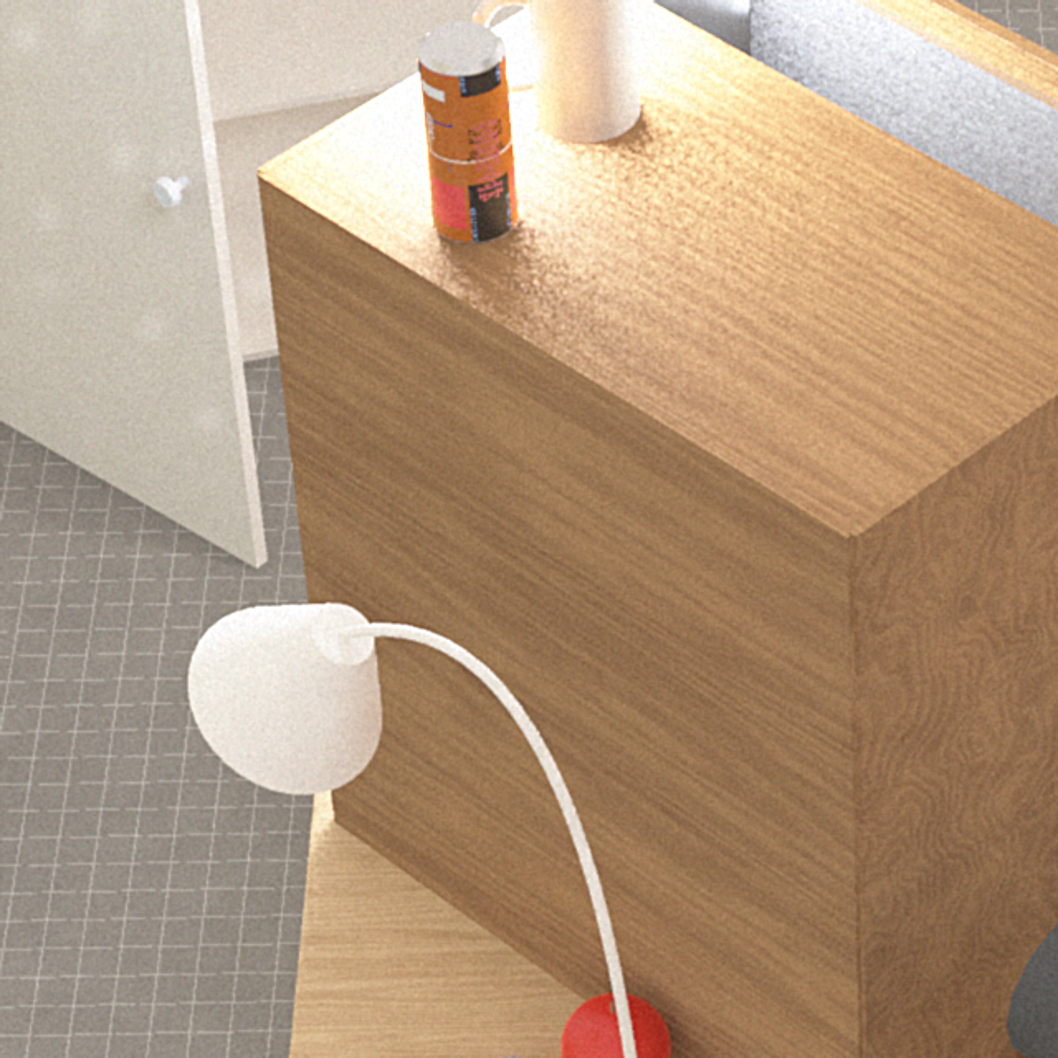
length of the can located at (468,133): 0.5ft.
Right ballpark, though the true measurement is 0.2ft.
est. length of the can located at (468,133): 0.2ft.
